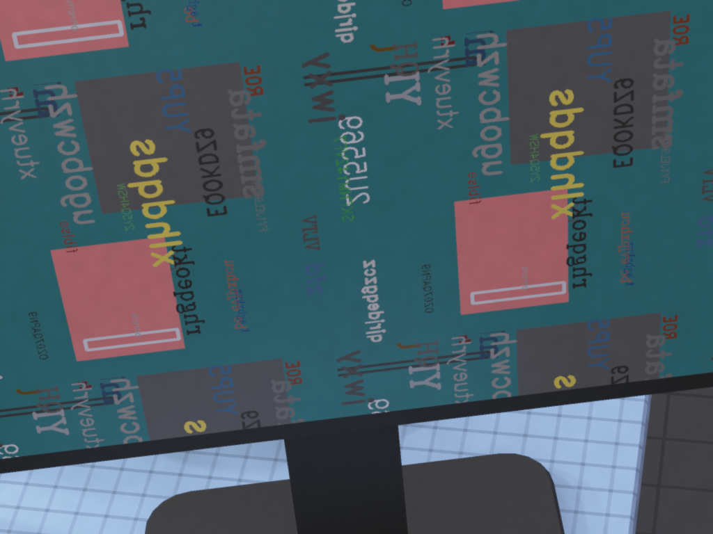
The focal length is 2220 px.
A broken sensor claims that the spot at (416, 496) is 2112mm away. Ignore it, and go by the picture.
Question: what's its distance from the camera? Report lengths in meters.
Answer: 1.183 metres

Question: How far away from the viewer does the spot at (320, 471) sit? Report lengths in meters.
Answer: 1.077 metres

